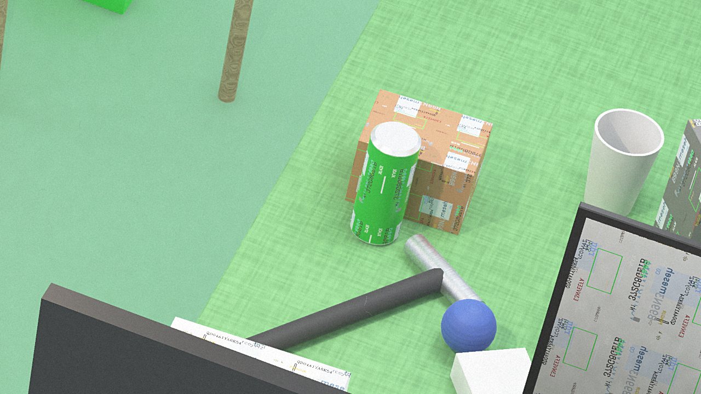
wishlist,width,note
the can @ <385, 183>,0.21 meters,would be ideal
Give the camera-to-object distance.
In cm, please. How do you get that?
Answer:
Actual size ≈ 5.2 cm
Edge pixels: (361, 177), (410, 189)
Size in the image = √((410 − 361)² + (189 − 177)²) = 50 px
Focal length ≈ 2950 px
Depth = focal length × actual size / size in the image = 2950 × 5.2 / 50 = 306.8 cm
